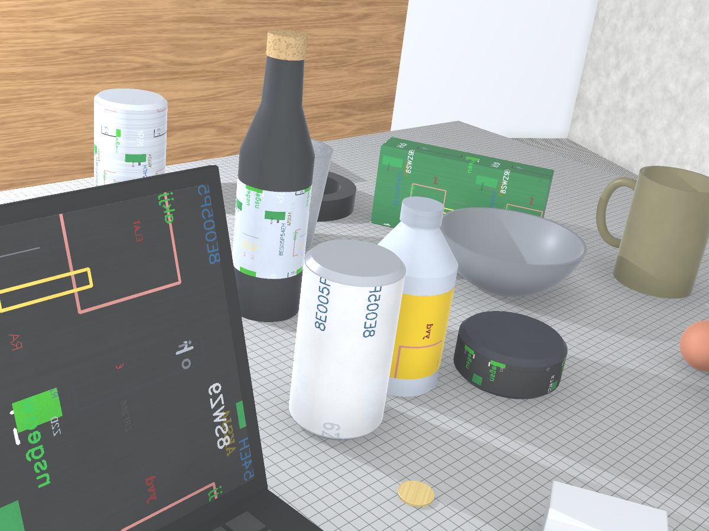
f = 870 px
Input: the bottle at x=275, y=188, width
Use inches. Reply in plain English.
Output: Approximately 2.3 in.
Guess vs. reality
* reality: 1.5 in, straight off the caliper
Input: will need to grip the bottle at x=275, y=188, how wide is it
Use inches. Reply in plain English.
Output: According to the information above, 1.5 in.
